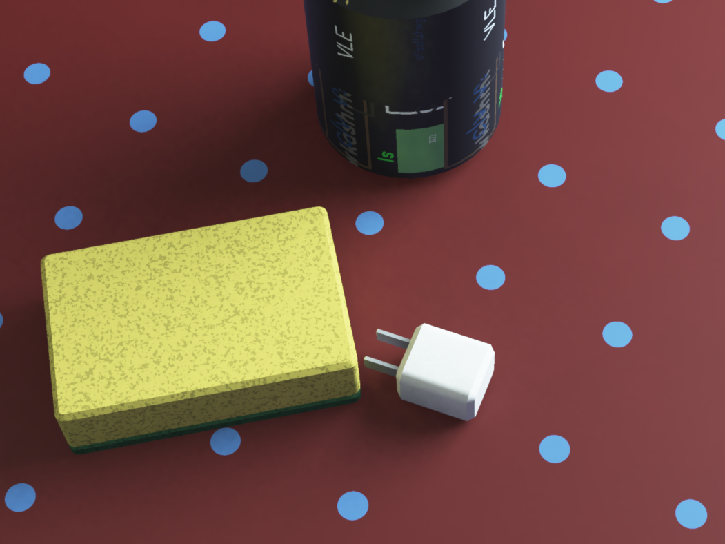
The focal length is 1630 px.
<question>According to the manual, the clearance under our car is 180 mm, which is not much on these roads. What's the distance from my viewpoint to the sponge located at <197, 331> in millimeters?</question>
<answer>617 mm</answer>
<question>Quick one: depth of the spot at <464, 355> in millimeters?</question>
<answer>618 mm</answer>
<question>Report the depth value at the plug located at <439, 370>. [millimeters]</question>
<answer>615 mm</answer>
